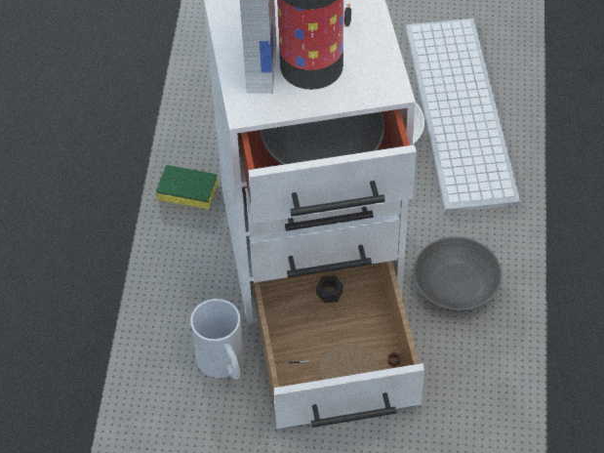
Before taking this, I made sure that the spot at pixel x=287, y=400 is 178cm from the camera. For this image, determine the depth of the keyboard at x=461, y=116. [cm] 213
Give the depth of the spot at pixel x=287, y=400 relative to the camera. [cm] 178
